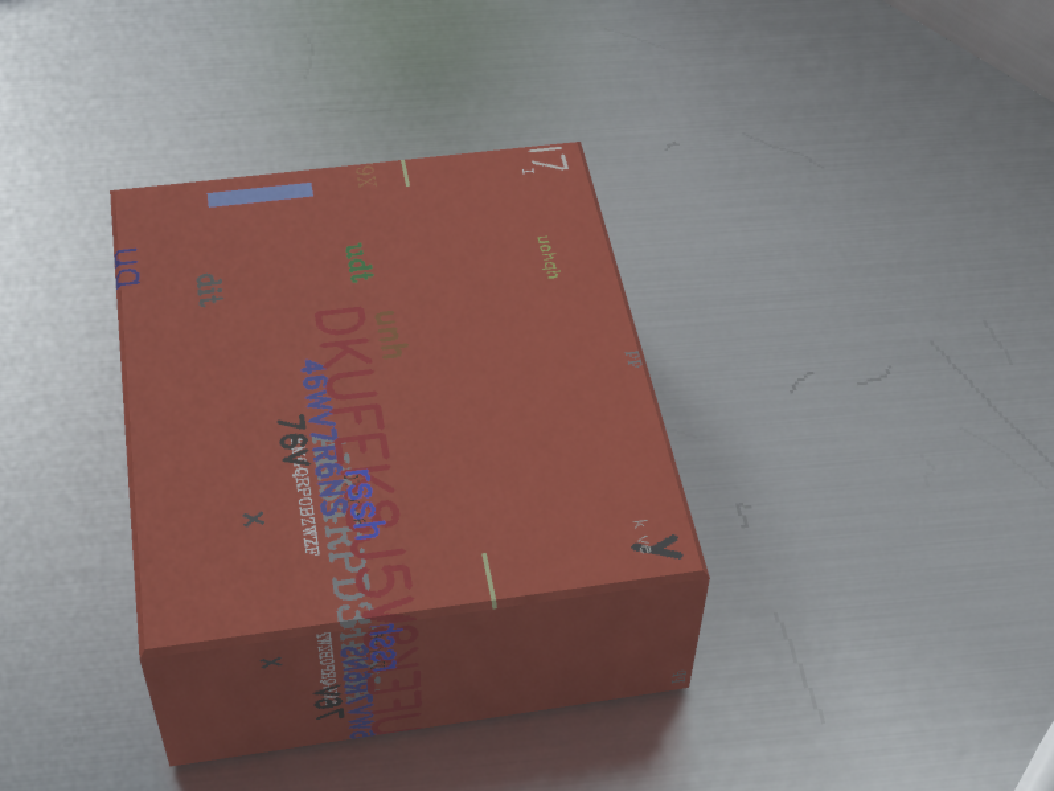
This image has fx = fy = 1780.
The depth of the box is 234 millimeters.
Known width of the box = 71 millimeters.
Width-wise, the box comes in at 71 millimeters.
